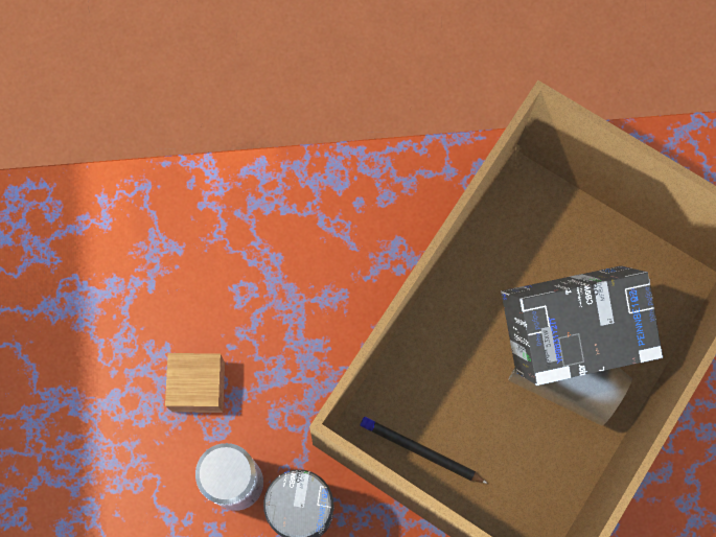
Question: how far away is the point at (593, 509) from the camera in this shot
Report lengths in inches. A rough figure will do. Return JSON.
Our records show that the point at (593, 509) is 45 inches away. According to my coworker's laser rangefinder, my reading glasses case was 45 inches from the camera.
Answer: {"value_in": 45}

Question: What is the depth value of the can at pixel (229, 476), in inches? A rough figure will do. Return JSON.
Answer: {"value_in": 42}

